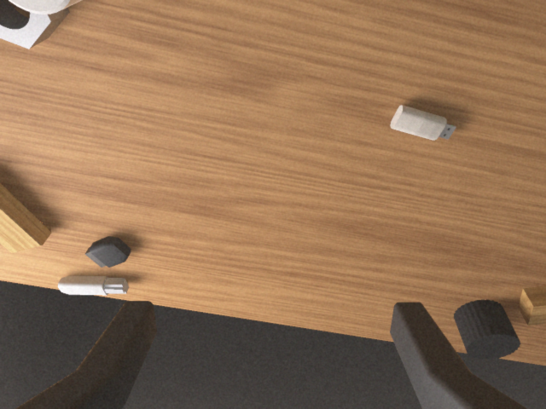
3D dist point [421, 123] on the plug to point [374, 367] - 224.6 cm
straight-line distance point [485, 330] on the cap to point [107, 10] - 31.6 cm
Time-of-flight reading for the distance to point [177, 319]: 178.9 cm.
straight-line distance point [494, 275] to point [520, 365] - 217.5 cm
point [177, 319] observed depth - 178.9 cm
